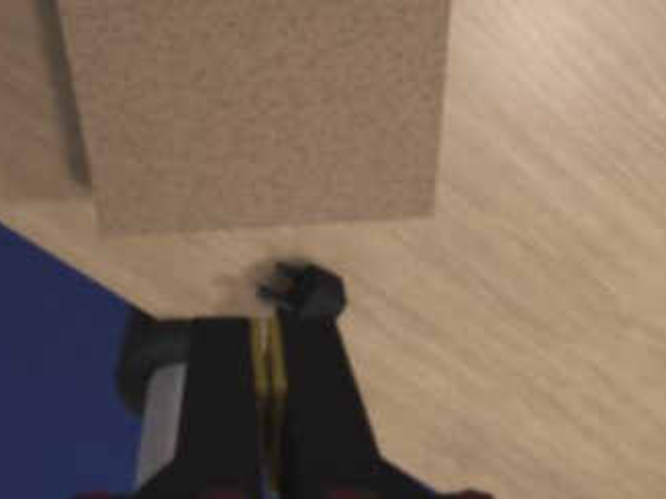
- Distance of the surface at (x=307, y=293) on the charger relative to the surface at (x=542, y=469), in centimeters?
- 27.1 cm
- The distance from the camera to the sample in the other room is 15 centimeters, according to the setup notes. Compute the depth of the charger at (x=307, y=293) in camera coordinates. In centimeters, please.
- 47.8 cm
